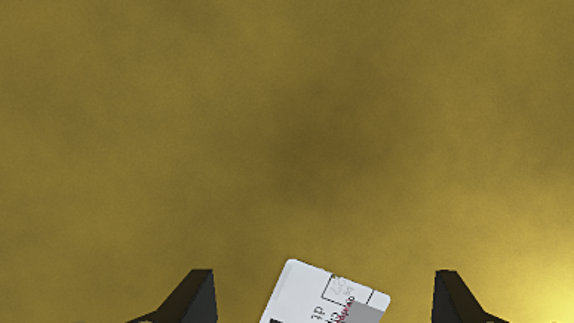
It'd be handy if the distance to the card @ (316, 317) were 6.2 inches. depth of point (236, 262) ~7.4 inches
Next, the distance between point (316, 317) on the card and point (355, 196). ~2.6 inches
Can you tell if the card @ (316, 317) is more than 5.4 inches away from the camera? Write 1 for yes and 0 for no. 1
